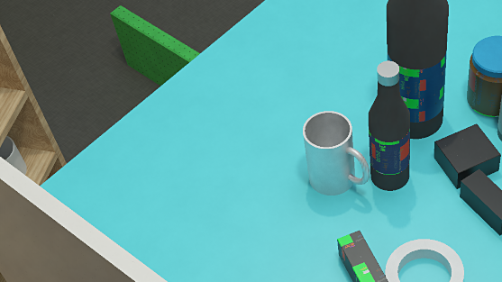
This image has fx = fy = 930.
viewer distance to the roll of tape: 1.34 meters
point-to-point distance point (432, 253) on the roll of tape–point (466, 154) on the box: 0.17 meters
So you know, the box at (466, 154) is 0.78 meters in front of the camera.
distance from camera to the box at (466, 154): 0.78 meters
